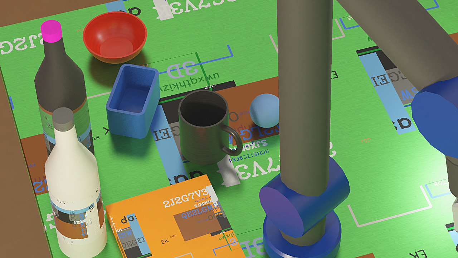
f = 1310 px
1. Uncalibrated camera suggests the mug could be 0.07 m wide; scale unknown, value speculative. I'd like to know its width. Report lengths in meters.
About 0.09 m
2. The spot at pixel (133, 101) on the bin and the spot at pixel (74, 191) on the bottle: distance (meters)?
About 0.37 m
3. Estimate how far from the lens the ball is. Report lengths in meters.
About 2.14 m
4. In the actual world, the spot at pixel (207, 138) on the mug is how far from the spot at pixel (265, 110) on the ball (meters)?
About 0.12 m
